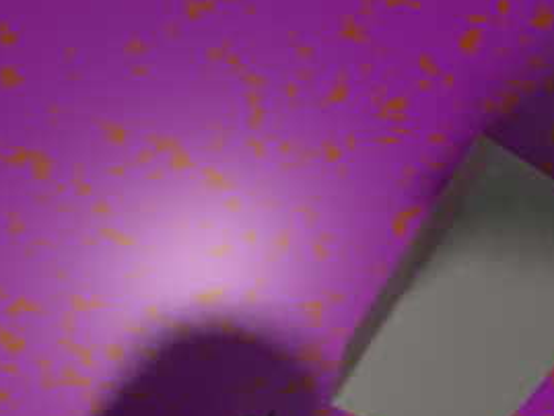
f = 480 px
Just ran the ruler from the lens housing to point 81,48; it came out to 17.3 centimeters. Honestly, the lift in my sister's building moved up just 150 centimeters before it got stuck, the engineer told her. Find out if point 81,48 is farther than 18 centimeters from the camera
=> No.
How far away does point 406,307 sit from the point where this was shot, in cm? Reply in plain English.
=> The depth is 13.3 centimeters.
